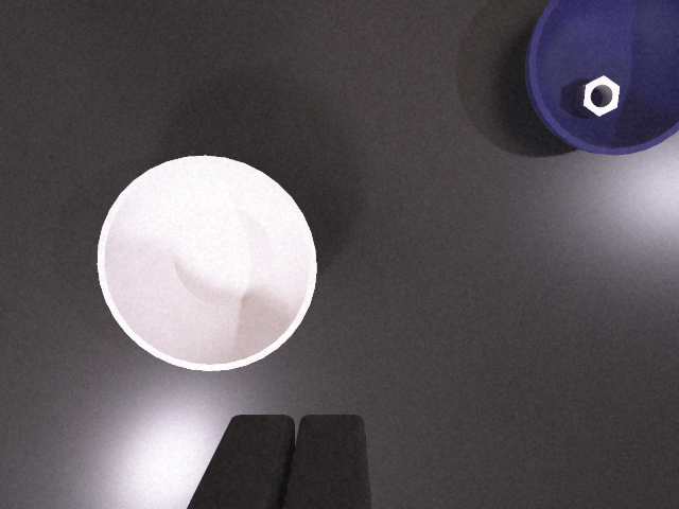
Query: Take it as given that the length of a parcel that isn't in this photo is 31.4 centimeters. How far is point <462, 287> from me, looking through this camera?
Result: ~24.9 centimeters
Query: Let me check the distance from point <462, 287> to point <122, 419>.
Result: ~19.4 centimeters
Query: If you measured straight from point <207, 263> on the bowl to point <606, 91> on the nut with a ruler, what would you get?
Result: ~21.1 centimeters
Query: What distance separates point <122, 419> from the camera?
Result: ~25.6 centimeters
